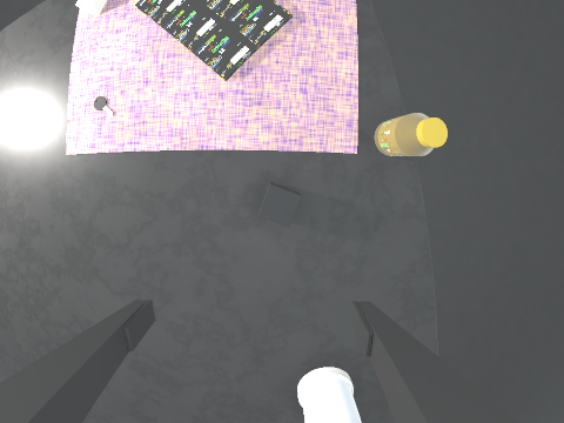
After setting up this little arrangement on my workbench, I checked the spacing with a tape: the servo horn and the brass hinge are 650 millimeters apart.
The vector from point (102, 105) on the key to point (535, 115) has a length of 1510 millimeters.
